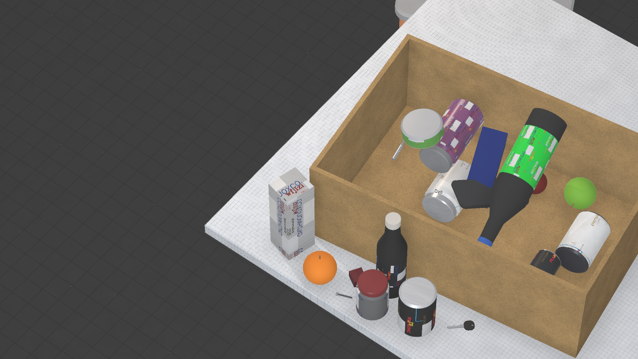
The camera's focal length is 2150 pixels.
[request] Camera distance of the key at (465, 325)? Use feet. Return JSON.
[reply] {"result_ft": 13.9}
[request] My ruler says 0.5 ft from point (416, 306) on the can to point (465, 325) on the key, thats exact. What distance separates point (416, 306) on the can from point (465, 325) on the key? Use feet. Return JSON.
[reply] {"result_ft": 0.5}
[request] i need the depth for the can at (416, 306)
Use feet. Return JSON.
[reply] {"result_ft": 14.1}
